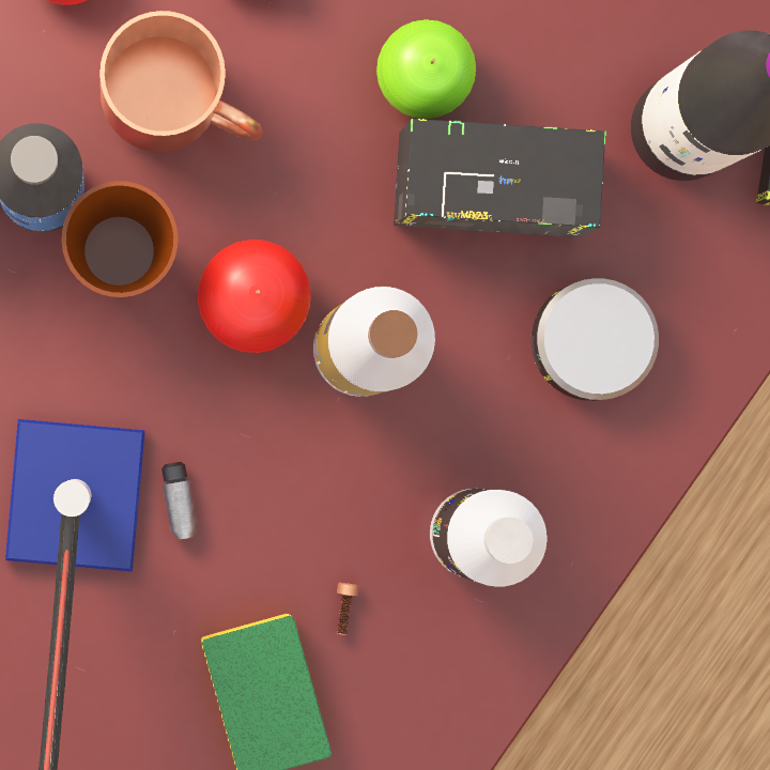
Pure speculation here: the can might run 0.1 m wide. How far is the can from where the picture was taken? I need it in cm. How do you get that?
Actual span ≈ 8.8 cm
Edges: (535, 359), (655, 319)
Span in pixels = √((655 - 535)² + (359 - 319)²) = 126 px
Focal length ≈ 2540 px
Depth = focal length · actual span / span in pixels = 2540 · 8.8 / 126 = 177.4 cm
